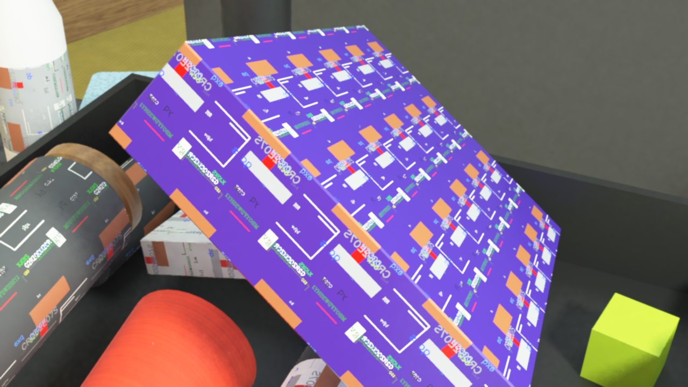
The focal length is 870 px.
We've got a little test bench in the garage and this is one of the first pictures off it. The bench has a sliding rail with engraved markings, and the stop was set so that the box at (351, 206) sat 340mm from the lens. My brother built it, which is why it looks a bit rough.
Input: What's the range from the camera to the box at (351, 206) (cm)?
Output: 34 cm
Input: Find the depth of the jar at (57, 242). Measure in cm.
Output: approx. 45.8 cm
